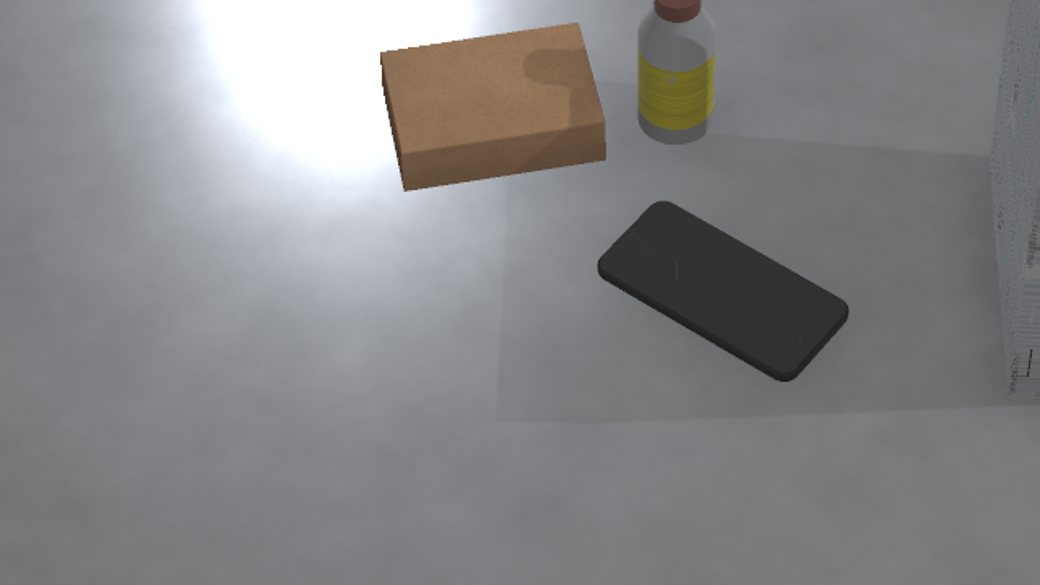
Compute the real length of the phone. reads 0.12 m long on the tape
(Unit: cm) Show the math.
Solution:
Actual span = 12.0 cm (from the question)
There's nothing to calculate: the length is 12.0 cm.
